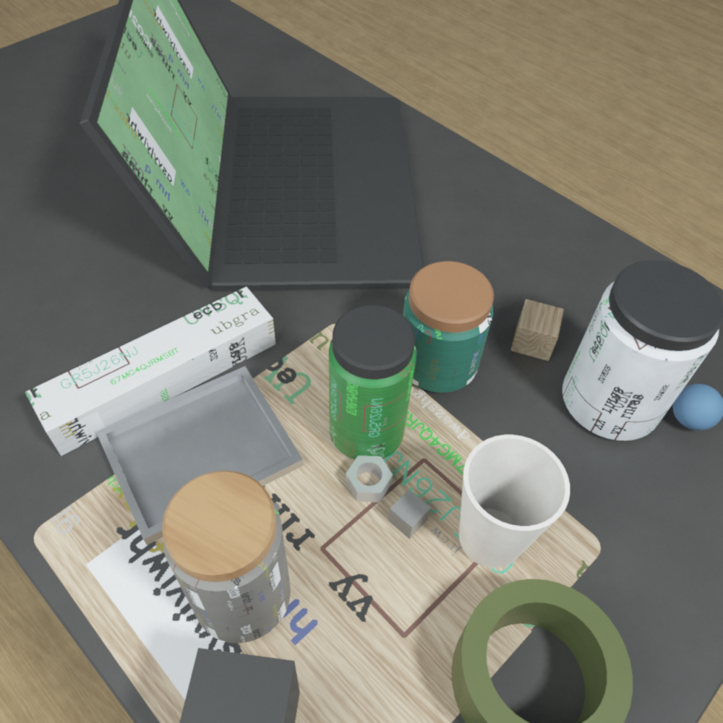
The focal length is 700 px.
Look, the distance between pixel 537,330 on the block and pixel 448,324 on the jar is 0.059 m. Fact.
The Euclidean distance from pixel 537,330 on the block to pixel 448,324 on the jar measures 0.059 m.
